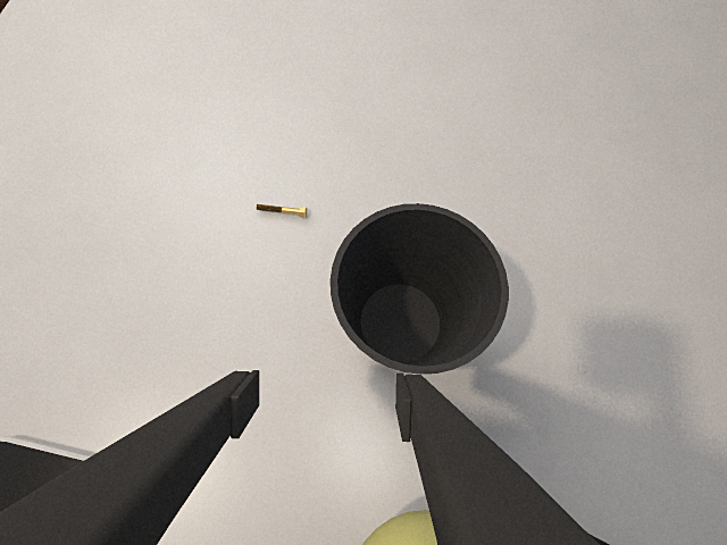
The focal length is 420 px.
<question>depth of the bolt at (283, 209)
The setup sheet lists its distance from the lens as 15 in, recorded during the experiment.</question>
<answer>15 in</answer>
